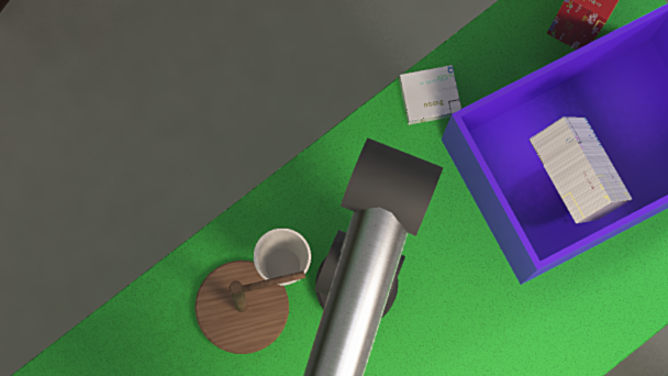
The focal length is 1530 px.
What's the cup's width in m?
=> 0.08 meters.
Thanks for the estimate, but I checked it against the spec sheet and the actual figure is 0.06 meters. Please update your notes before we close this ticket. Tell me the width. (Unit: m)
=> 0.06 meters.
